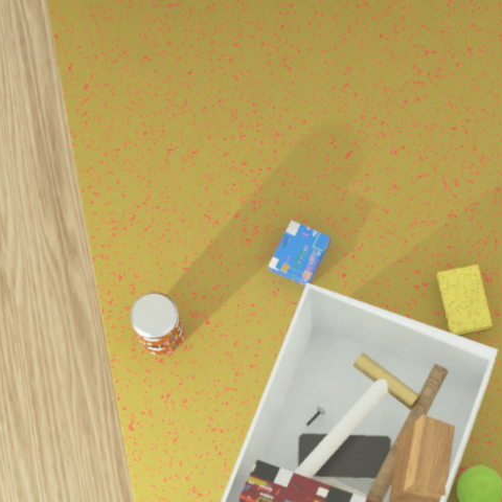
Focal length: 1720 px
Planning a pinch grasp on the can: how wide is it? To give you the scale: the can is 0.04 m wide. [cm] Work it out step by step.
Real size = 4.0 cm (given)
There's nothing to calculate: the width is 4.0 cm.
